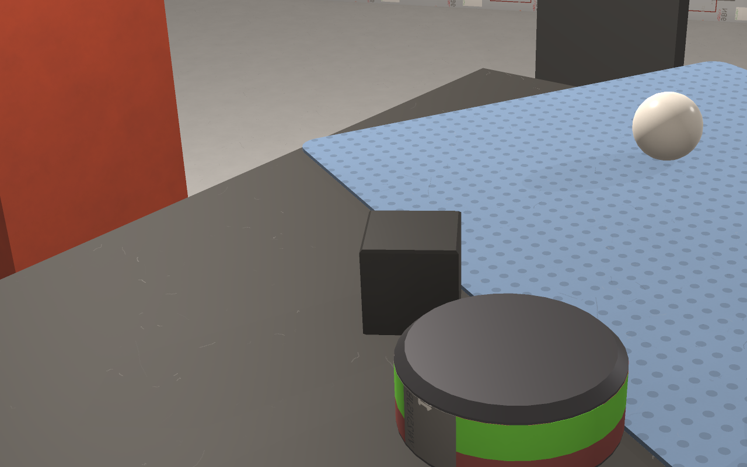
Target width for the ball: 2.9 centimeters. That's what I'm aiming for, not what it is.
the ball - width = 3.9 centimeters
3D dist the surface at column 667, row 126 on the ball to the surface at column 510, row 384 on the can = 29.1 centimeters
